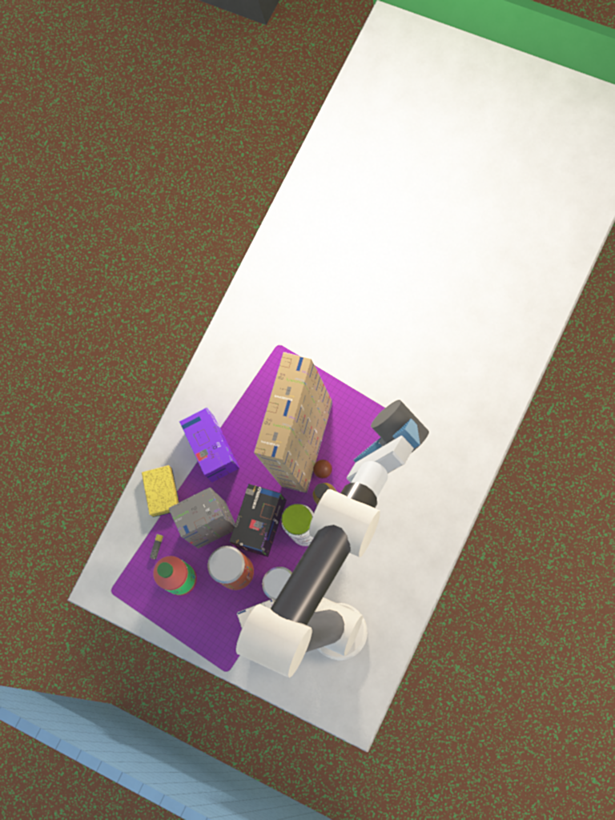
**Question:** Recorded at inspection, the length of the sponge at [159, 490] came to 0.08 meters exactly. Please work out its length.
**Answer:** 0.08 meters

